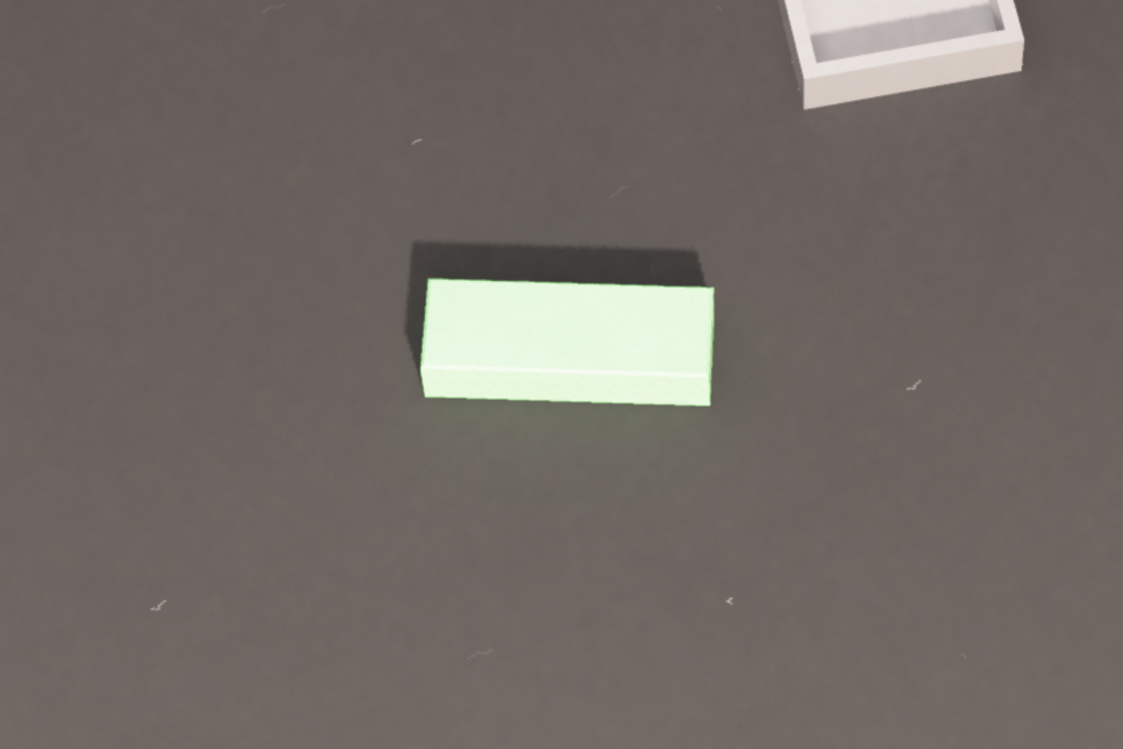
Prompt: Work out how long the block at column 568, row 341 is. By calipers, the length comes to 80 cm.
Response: 80 cm can't be right. It looks like about 80 millimetres.

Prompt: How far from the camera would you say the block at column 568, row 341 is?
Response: 1162 millimetres.

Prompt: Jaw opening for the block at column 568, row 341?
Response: 33 millimetres.

